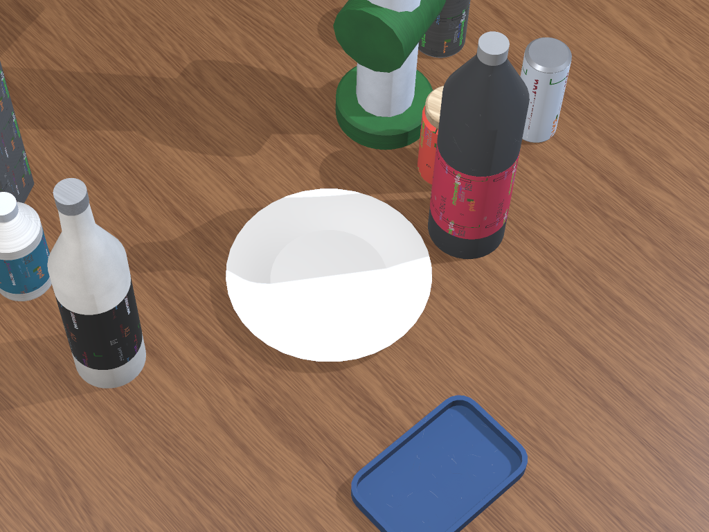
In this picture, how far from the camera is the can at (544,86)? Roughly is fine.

Roughly 1.6 metres.

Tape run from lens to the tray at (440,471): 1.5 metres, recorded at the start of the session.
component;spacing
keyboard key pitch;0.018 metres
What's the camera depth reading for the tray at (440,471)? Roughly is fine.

1.5 metres.

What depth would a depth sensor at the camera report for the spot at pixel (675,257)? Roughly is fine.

Roughly 1.7 metres.

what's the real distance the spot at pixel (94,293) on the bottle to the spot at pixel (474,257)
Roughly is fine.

Roughly 0.5 metres.

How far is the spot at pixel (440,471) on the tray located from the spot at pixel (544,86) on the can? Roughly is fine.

Roughly 0.5 metres.

